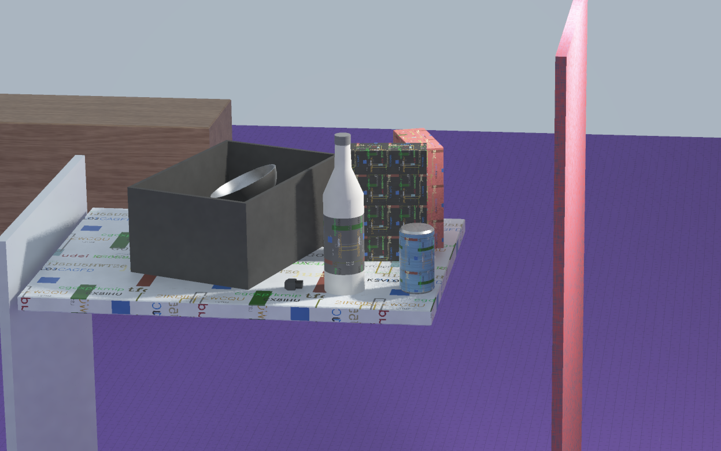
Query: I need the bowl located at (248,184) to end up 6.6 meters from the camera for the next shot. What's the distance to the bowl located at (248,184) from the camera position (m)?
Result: 5.22
